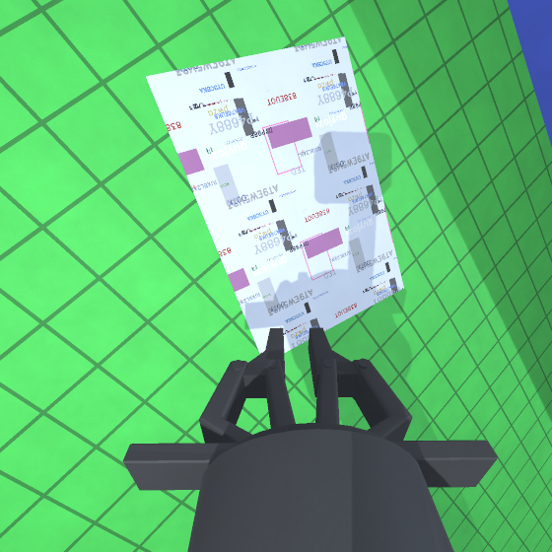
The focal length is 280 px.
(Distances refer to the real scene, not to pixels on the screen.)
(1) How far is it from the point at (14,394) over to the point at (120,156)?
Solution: 222 mm
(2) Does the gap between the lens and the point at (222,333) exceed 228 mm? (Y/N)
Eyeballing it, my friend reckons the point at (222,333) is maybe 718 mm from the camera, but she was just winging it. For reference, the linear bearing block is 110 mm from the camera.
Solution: Y
